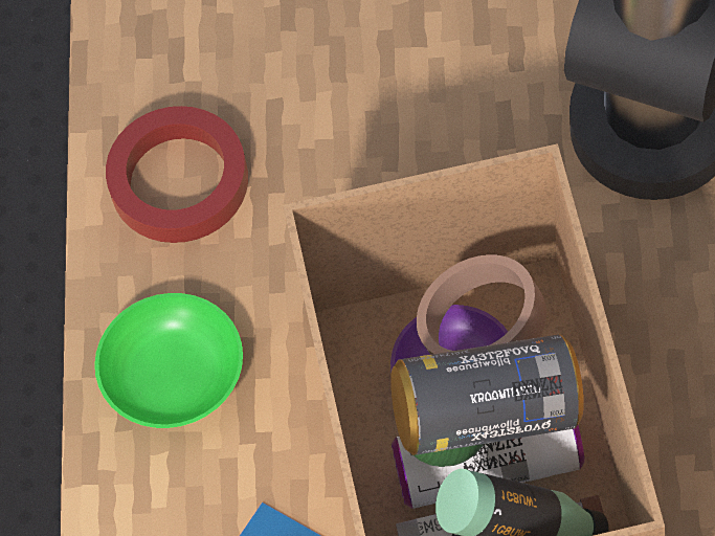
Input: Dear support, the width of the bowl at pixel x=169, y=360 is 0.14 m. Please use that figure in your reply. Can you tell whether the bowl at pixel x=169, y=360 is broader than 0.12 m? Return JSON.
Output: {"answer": true}
